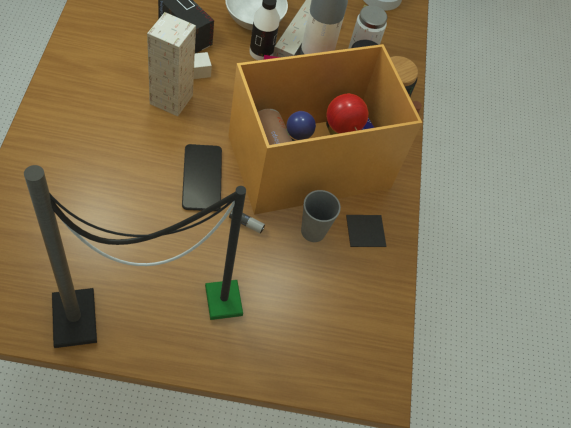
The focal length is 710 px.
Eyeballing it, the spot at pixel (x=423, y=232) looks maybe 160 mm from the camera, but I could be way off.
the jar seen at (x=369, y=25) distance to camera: 1572 mm
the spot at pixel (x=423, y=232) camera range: 2295 mm
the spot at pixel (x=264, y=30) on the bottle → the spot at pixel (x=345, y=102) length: 340 mm
